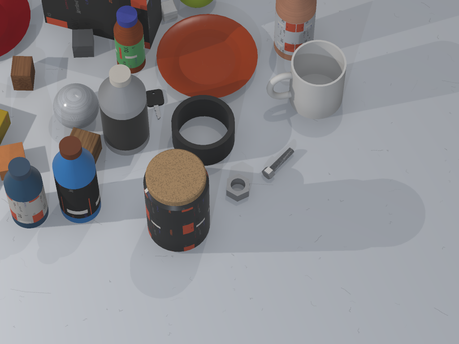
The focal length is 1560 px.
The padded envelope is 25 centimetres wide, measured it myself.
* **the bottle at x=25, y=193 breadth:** 5 centimetres
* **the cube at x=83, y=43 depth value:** 232 centimetres
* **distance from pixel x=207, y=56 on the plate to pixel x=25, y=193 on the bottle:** 39 centimetres
